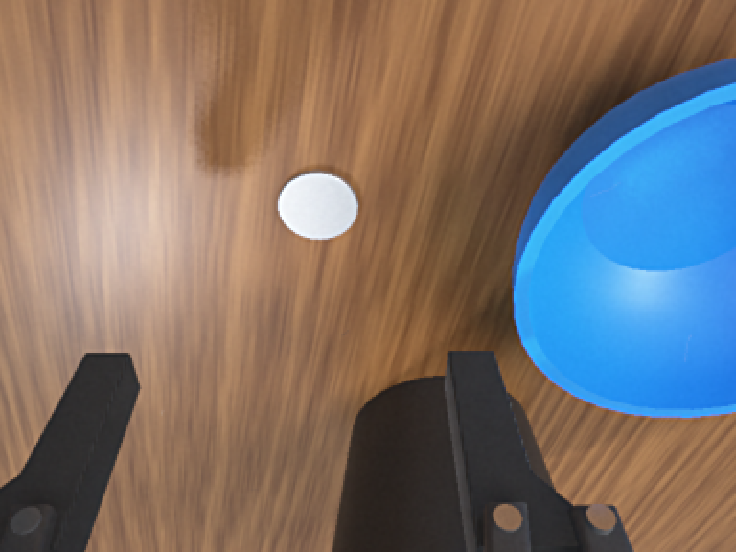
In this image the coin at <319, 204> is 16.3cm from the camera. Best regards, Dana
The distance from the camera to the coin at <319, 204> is 16.3cm.
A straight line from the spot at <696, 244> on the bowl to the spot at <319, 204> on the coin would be 9.6cm long.
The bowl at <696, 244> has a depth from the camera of 16.9cm.
